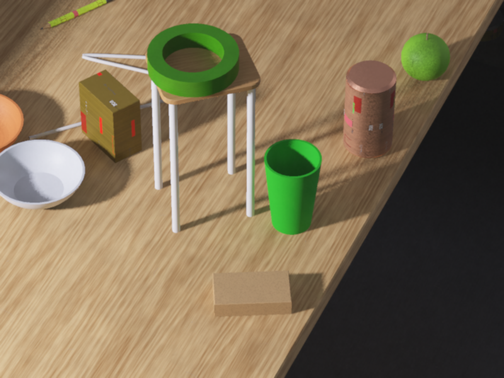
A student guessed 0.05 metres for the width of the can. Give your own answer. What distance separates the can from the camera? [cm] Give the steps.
Real size ≈ 6.5 cm
Endpoints: (345, 108), (394, 110)
Size in pixels = sqrt((394 - 345)^2 + (110 - 108)^2) = 49 px
Focal length ≈ 2180 px
Distance = focal length * real size / size in pixels = 2180 * 6.5 / 49 = 289.2 cm
